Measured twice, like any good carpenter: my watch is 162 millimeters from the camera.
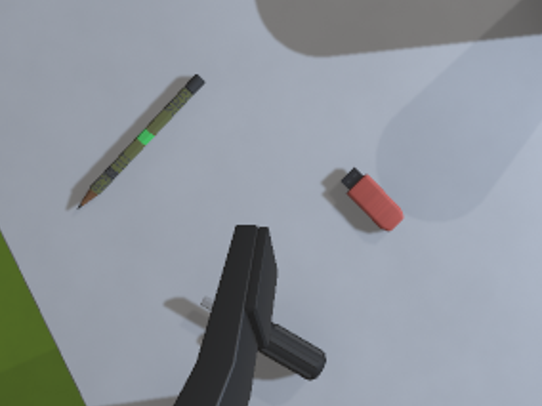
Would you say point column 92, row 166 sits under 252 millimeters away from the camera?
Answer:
No
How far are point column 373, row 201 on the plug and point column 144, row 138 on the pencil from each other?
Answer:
159 millimeters
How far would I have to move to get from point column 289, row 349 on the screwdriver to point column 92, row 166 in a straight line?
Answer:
181 millimeters
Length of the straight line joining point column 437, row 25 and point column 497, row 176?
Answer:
114 millimeters
